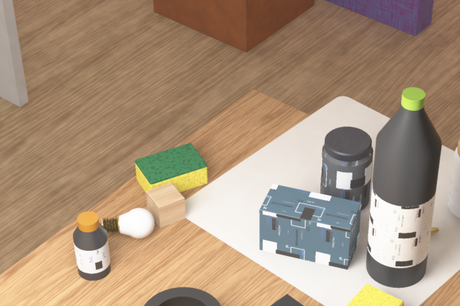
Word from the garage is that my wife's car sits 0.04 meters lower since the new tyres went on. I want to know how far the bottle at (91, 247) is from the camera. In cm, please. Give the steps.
Physical size ~ 4.7 cm
Edge pixels: (74, 248), (107, 243)
Apparent size = sqrt((107 - 74)**2 + (248 - 243)**2) = 33 px
Focal length ~ 1180 px
Depth = focal length * physical size / apparent size = 1180 * 4.7 / 33 = 168.1 cm
